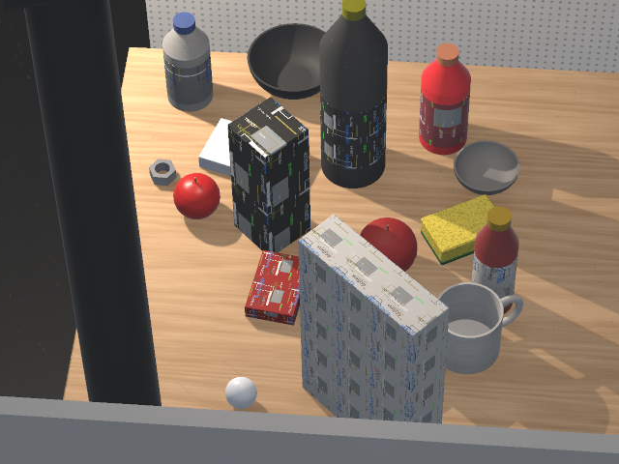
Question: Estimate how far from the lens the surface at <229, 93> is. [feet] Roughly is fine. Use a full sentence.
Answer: In camera coordinates, the surface at <229, 93> has a depth of 10 ft.

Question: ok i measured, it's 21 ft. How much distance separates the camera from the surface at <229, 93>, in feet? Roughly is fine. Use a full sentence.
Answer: The range from the camera to the surface at <229, 93> is 21 ft.

